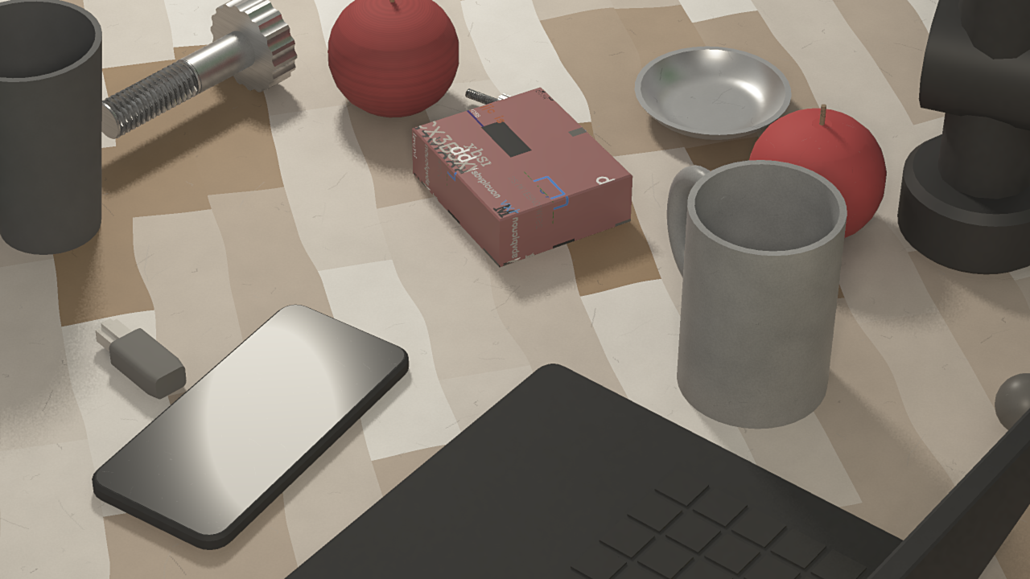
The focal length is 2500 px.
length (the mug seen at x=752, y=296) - 11.5 centimetres
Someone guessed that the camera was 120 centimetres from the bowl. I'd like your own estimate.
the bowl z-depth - 126.6 centimetres
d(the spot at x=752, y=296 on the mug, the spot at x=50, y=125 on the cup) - 32.5 centimetres
